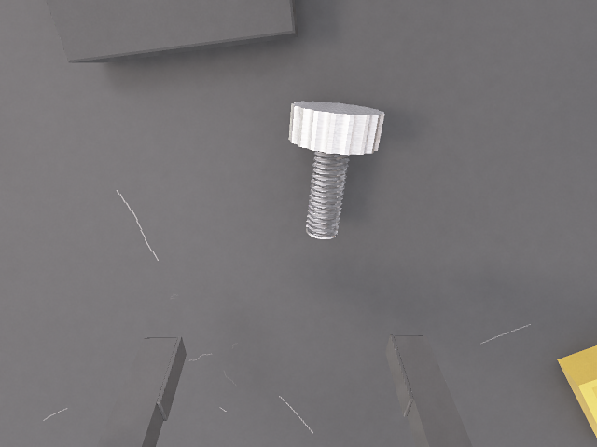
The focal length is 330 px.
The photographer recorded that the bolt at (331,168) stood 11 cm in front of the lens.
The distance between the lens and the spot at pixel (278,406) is 19.5 cm.
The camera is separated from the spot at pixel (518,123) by 12 cm.
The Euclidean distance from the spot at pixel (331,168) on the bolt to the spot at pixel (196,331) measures 11.7 cm.
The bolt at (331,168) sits 11 cm from the camera.
